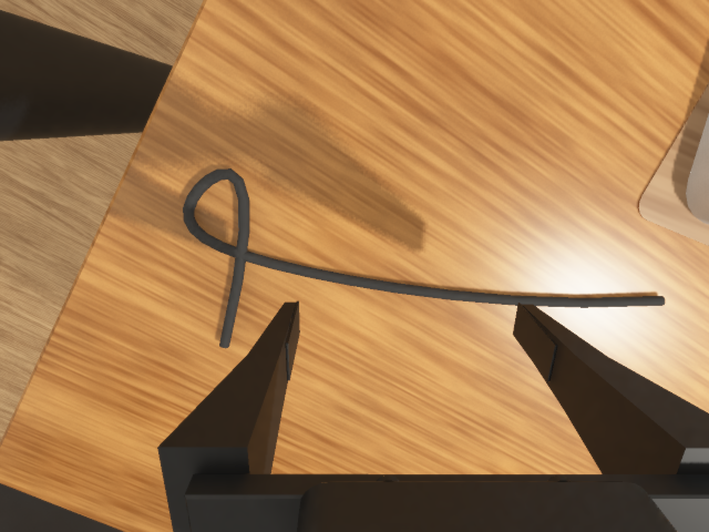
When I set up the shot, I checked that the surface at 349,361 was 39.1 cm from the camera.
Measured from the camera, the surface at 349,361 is 39.1 cm away.
